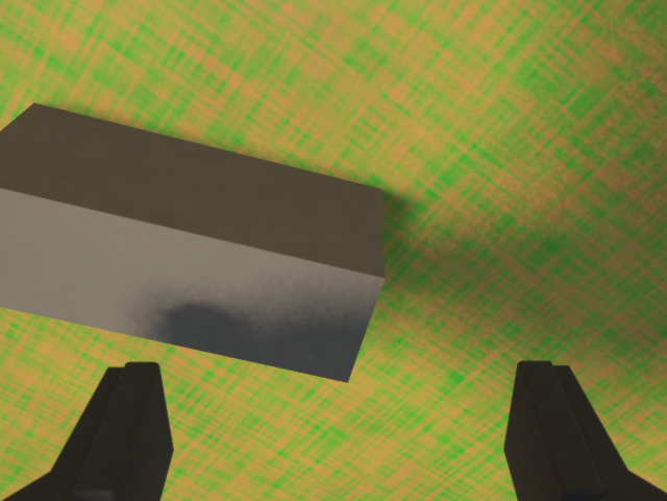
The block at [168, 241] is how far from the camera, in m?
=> 0.139
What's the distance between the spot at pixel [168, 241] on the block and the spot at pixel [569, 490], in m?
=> 0.085
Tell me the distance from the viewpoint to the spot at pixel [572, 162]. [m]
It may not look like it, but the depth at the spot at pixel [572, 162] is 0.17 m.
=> 0.17
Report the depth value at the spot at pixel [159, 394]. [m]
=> 0.127
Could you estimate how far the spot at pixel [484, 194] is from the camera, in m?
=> 0.175
